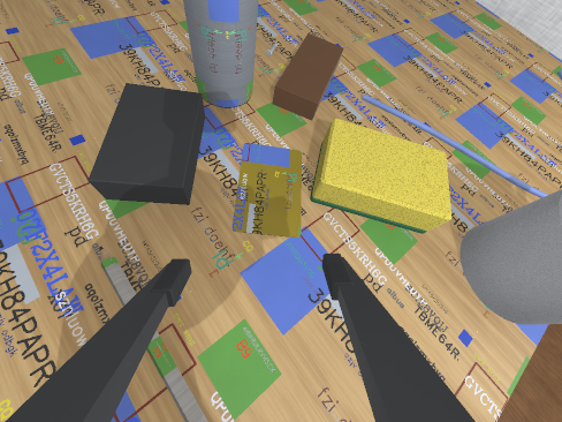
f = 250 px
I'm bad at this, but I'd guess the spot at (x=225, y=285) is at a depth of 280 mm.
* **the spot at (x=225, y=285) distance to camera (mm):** 176
